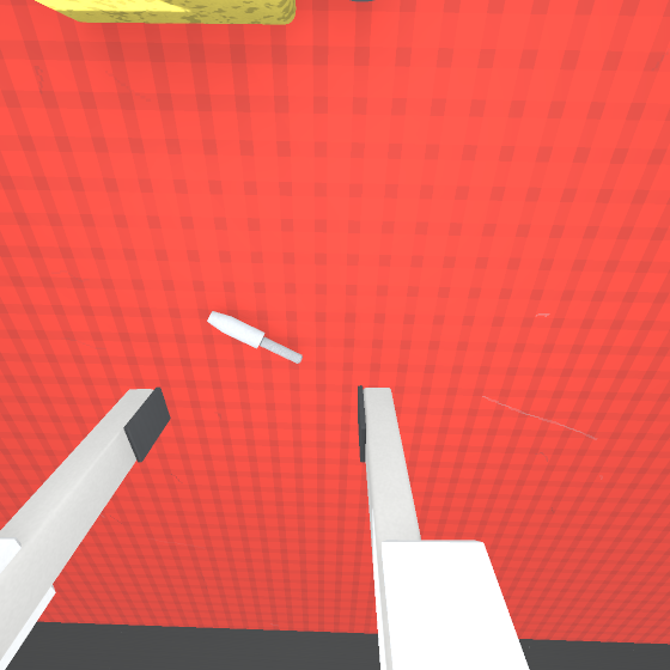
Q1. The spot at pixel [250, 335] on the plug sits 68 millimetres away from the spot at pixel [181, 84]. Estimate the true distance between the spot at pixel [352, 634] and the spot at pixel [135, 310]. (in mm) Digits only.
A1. 329

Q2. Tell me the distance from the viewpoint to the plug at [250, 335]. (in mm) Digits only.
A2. 110

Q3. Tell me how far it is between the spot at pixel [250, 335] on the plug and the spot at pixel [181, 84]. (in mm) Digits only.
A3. 68

